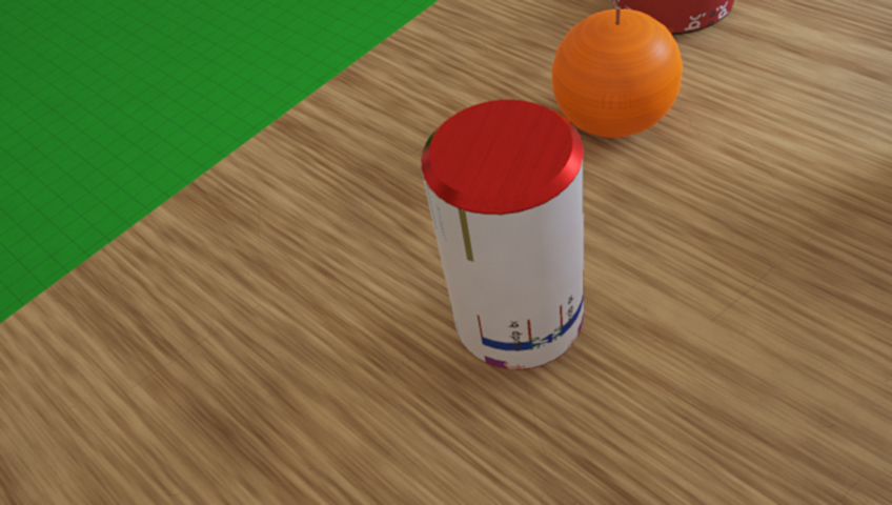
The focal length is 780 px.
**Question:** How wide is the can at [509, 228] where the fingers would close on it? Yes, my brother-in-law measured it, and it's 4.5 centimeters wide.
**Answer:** Based on your figure, 4.5 centimeters.

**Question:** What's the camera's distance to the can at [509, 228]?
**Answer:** The depth is 22 centimeters.

